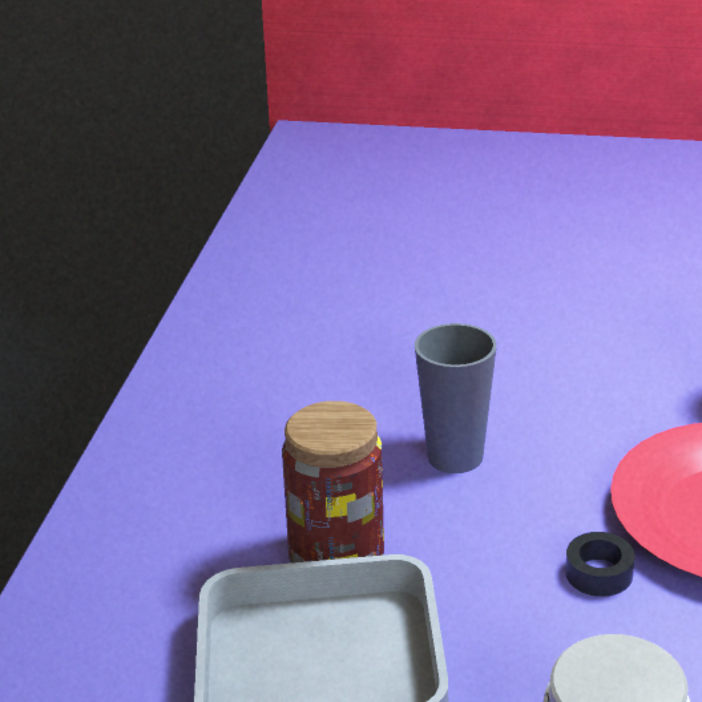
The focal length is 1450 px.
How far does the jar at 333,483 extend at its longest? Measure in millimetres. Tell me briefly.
The overall length of the jar at 333,483 works out to 113 mm.
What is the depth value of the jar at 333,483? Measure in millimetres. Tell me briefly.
The camera sees the jar at 333,483 at a depth of 1027 mm.
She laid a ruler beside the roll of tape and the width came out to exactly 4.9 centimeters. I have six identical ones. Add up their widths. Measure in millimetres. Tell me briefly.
It works out to 294 mm.
